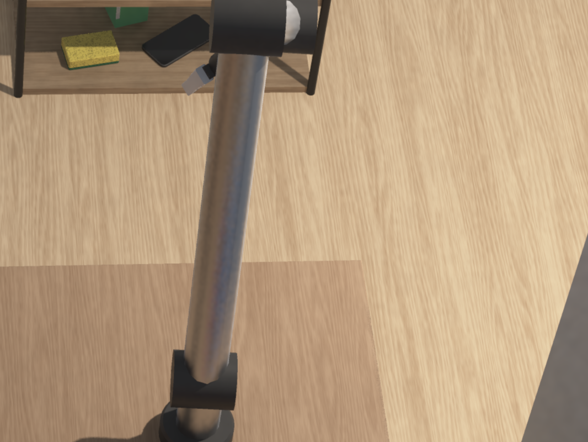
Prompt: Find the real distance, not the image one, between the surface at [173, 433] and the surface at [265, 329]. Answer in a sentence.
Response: A string stretched from the surface at [173, 433] to the surface at [265, 329] would measure 0.26 m.

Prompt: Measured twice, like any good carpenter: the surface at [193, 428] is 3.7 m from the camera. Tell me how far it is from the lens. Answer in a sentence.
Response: In camera coordinates, the surface at [193, 428] has a depth of 3.7 m.

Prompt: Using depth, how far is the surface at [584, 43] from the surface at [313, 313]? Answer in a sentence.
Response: The direct distance between the surface at [584, 43] and the surface at [313, 313] works out to 1.77 m.

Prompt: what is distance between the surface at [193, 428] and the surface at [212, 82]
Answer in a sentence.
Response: A straight line from the surface at [193, 428] to the surface at [212, 82] would be 1.71 m long.

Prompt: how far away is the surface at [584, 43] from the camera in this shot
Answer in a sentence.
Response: The surface at [584, 43] sits 5.51 m from the camera.

